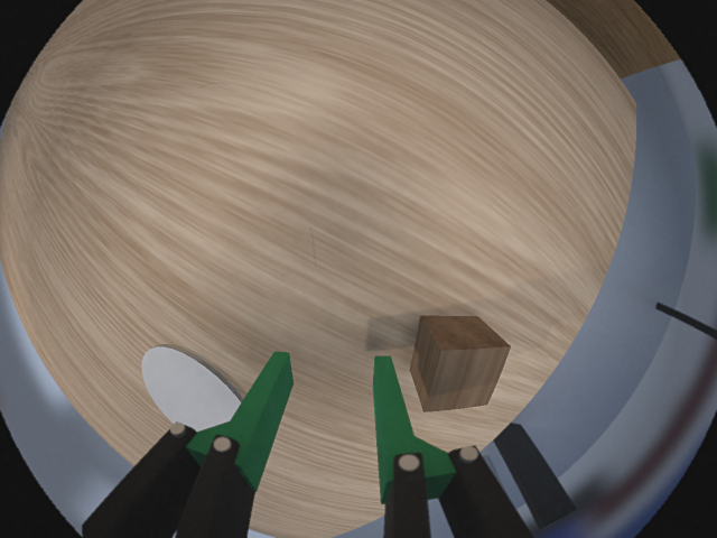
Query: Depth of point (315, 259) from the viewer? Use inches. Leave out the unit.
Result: 4.2
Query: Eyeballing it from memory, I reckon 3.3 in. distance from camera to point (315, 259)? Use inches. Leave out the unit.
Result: 4.2
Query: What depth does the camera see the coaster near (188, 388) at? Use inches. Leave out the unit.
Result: 4.7
